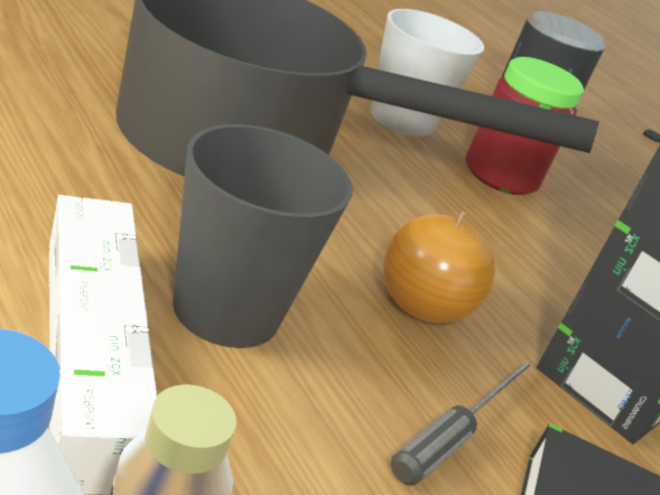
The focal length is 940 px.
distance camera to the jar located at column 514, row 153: 76 cm
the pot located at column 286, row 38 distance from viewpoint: 76 cm
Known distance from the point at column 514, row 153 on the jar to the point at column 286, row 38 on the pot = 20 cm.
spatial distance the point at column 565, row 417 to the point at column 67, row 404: 29 cm
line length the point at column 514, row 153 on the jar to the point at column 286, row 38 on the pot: 20 cm
